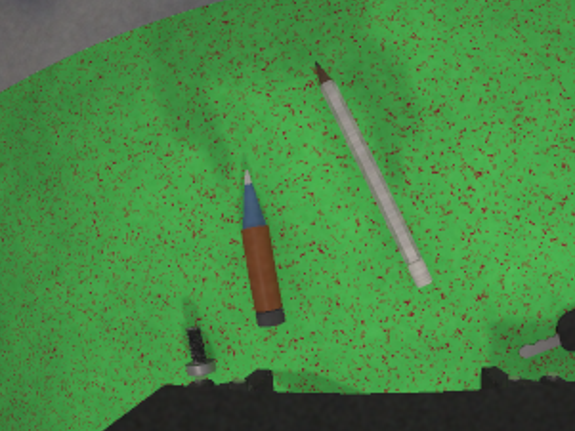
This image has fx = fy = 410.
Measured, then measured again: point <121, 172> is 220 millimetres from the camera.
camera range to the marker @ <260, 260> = 181 millimetres
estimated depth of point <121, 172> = 220 millimetres
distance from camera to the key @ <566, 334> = 152 millimetres
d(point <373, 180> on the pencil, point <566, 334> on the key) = 117 millimetres
